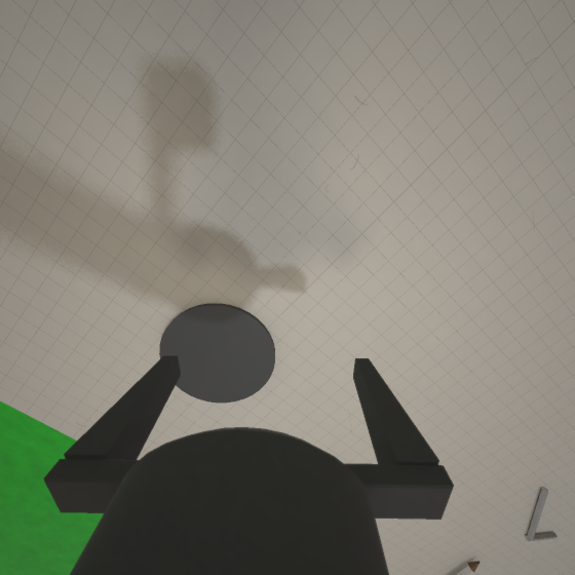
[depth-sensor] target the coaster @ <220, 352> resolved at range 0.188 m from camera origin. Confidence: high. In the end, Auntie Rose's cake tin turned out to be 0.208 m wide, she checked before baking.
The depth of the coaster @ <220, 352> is 0.188 m.
